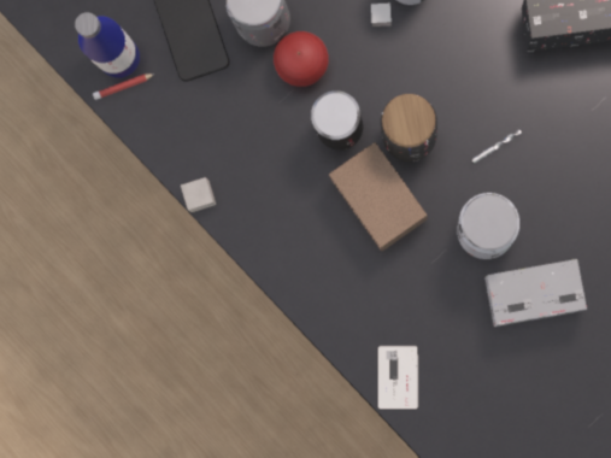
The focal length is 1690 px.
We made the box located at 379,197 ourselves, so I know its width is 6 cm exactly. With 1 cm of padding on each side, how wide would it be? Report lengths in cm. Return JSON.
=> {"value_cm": 8}
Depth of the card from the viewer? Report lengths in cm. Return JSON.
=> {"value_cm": 178}
